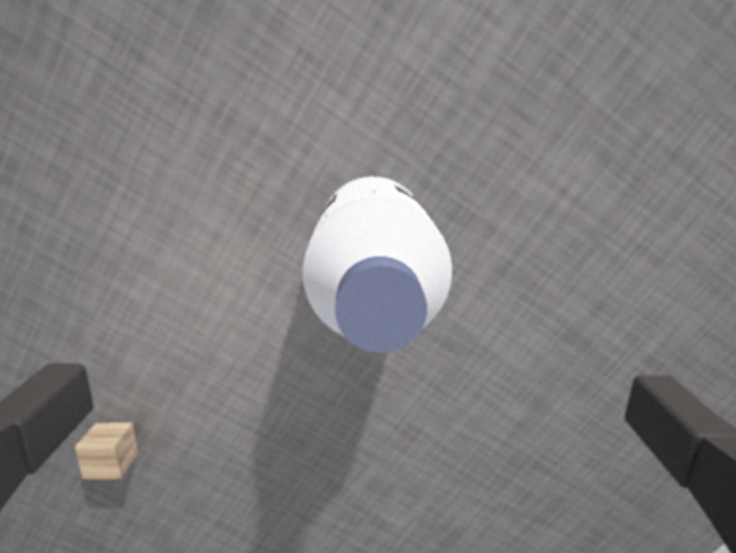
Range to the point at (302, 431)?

31.2 centimeters

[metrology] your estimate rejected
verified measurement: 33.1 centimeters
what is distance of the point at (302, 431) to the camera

33.1 centimeters

